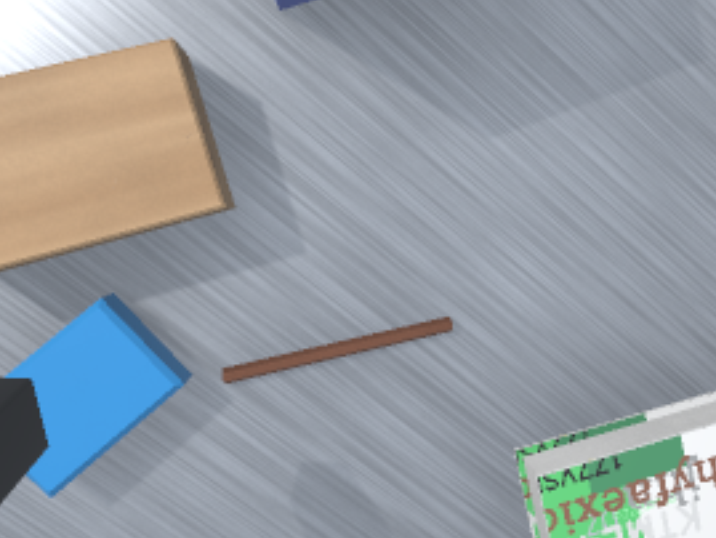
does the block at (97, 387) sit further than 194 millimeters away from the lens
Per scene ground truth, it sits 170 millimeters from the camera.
No

